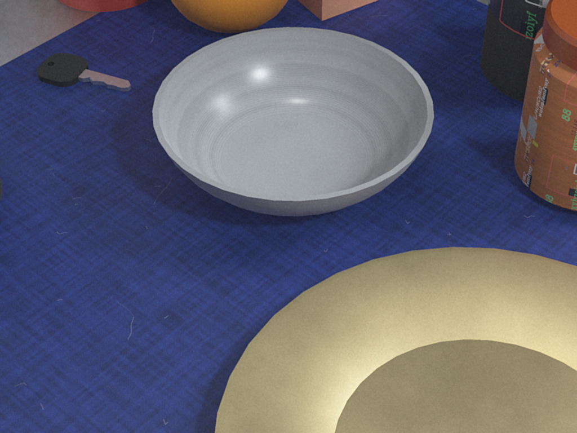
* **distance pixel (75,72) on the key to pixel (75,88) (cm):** 1
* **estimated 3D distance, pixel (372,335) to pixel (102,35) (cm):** 28
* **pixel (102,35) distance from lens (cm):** 66
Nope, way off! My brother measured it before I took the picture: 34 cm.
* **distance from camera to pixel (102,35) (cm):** 34
